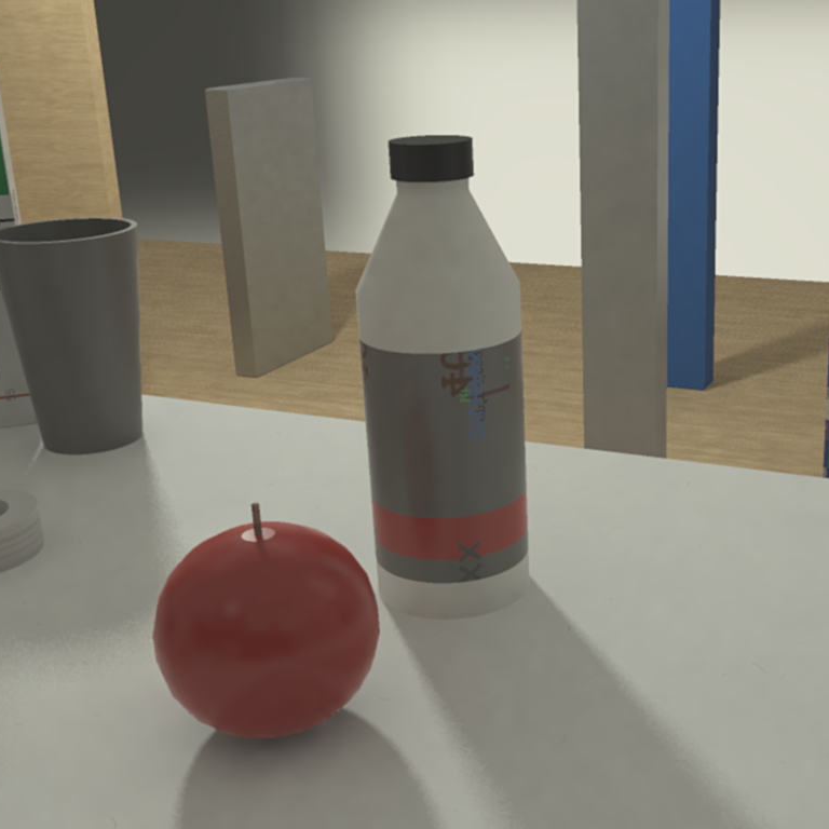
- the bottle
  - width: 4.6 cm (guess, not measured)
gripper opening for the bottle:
5.8 cm
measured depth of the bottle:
44.3 cm
